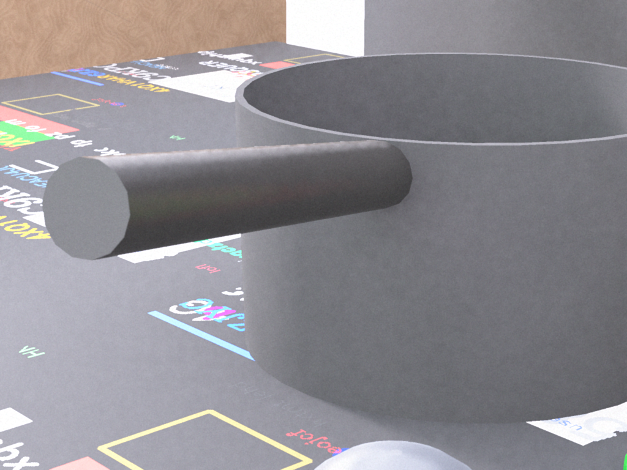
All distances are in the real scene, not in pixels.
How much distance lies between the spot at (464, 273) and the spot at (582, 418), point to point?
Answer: 0.067 m
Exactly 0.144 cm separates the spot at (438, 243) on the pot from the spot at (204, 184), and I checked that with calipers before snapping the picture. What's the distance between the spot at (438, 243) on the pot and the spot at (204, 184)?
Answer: It looks closer to 0.144 m, so I'd double-check that 0.144 cm.
